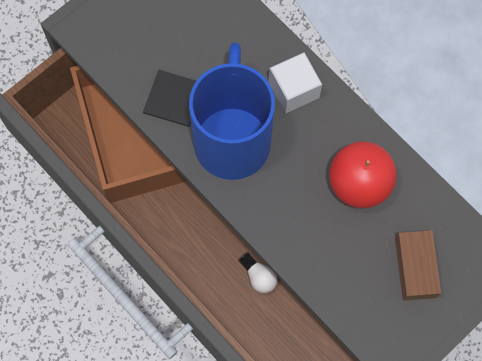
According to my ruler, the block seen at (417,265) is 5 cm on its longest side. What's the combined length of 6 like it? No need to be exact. 30 cm
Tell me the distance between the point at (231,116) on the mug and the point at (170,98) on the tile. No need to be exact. ~5 cm
